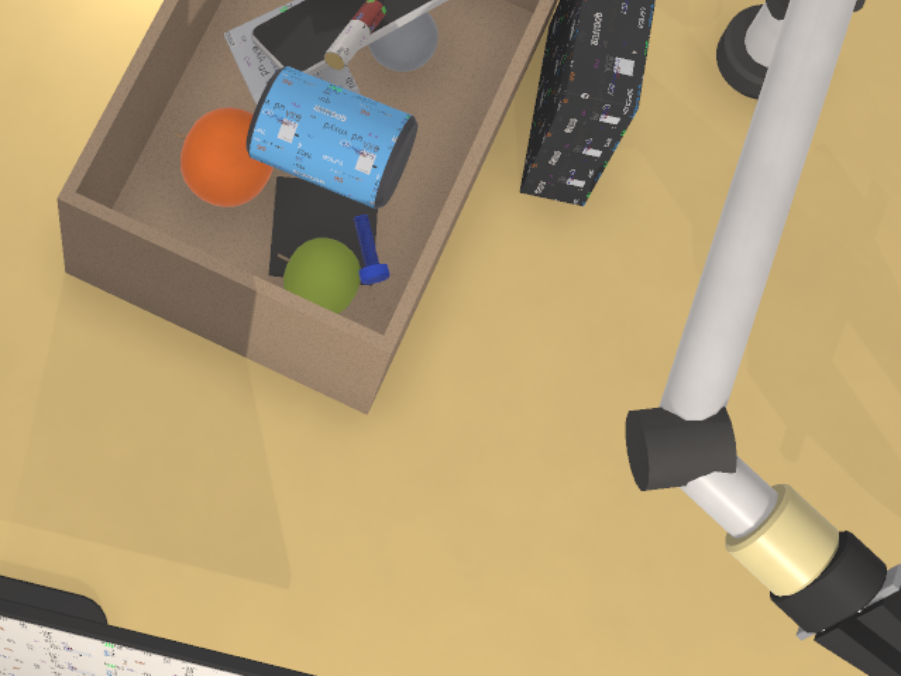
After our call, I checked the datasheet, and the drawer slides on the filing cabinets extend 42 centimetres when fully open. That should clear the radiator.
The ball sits 169 centimetres from the camera.
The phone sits 166 centimetres from the camera.
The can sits 154 centimetres from the camera.
